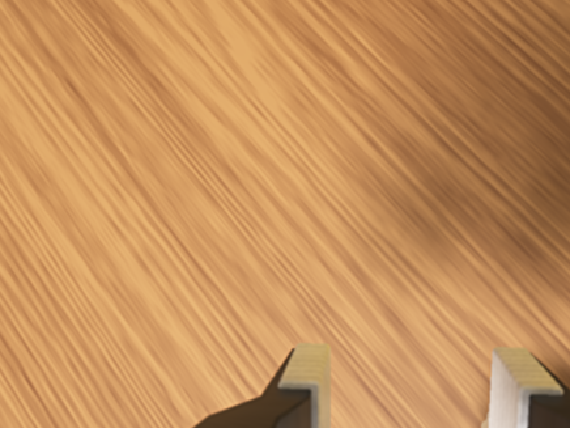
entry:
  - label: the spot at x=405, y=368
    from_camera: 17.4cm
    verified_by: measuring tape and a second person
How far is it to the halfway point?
8.7cm.
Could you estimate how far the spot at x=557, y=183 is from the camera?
15.7cm.
